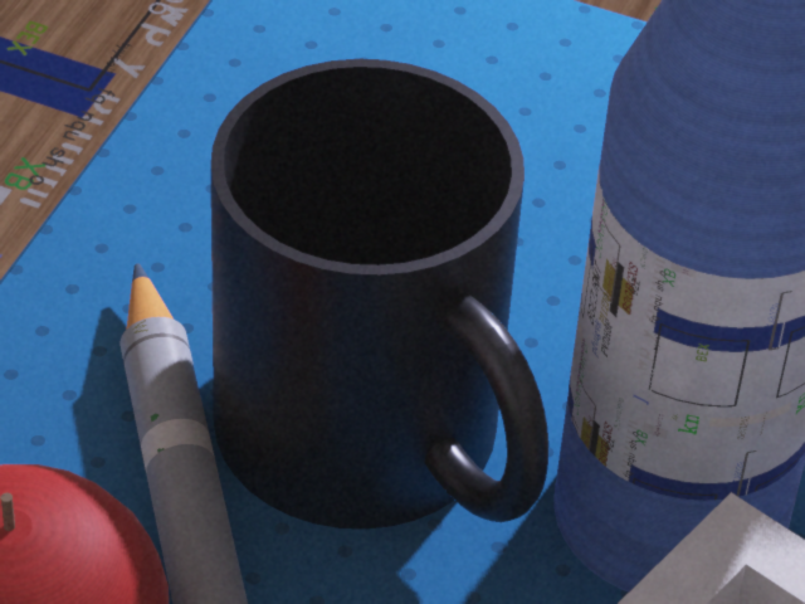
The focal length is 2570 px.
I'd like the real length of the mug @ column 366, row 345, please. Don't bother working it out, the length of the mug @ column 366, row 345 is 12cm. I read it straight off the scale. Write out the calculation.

True span = 12.0 cm (from the question)
There's nothing to calculate: the length is 12.0 cm.
